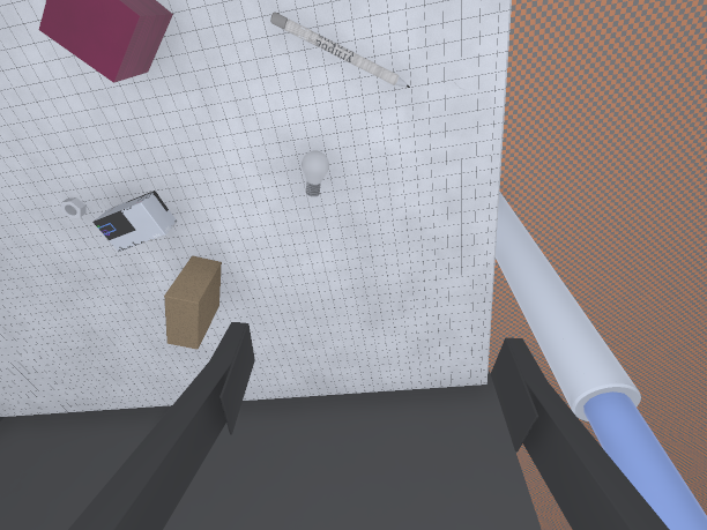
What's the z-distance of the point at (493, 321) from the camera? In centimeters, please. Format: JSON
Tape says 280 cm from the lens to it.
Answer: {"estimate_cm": 280}
